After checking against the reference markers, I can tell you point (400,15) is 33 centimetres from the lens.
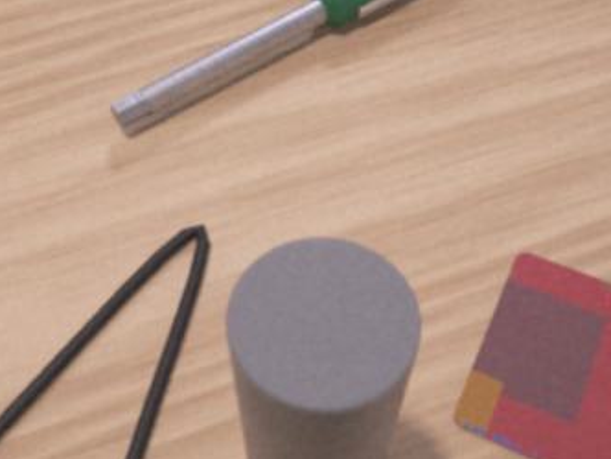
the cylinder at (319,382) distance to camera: 14 centimetres
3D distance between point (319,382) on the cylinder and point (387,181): 16 centimetres
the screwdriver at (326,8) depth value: 31 centimetres
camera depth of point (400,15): 33 centimetres
